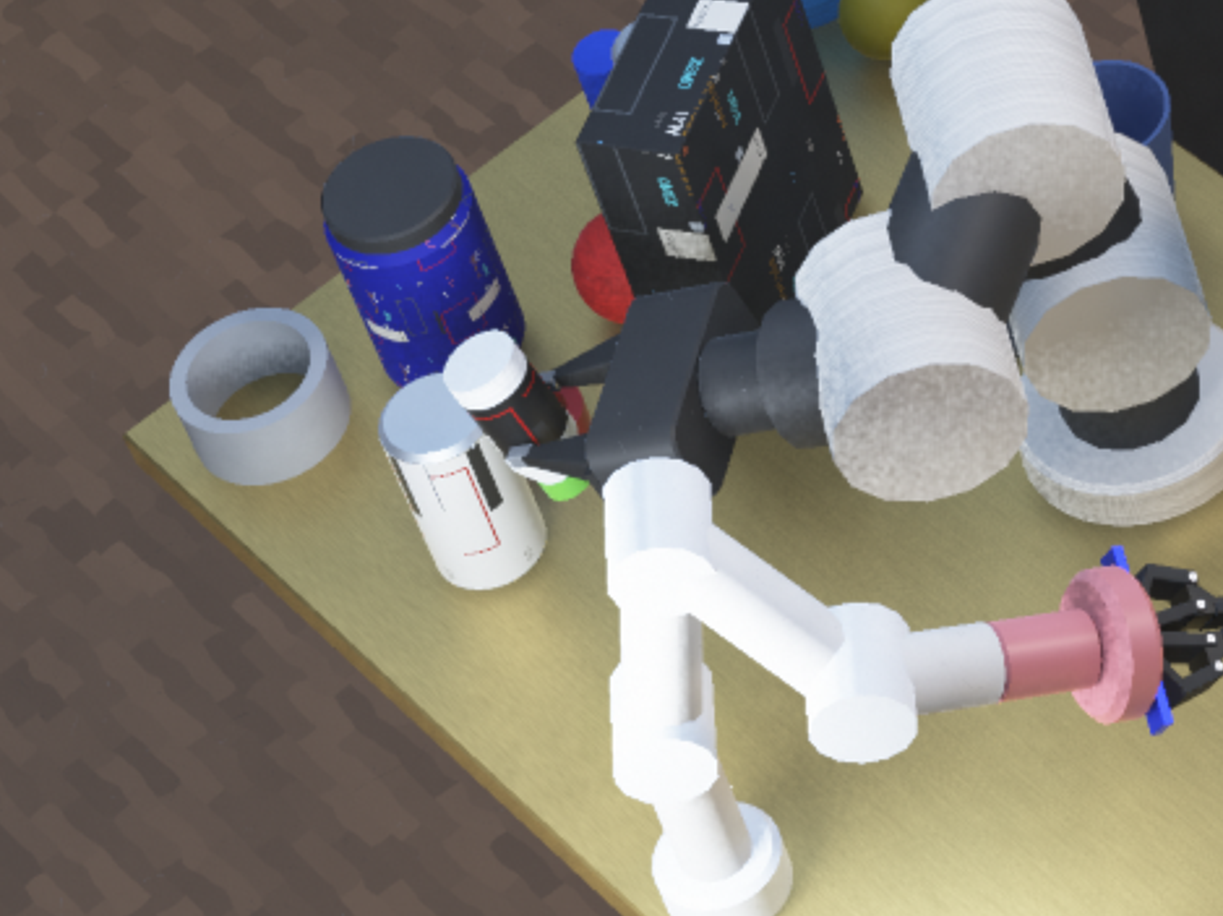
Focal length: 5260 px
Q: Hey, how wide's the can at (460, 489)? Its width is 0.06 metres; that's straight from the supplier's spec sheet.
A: 0.06 metres
